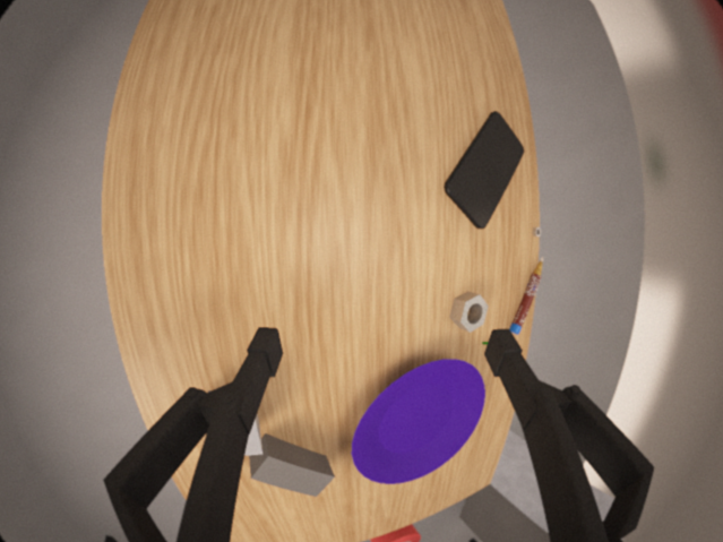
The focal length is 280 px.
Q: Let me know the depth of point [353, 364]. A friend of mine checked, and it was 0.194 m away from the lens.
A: 0.194 m
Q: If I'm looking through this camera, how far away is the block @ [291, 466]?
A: around 0.158 m
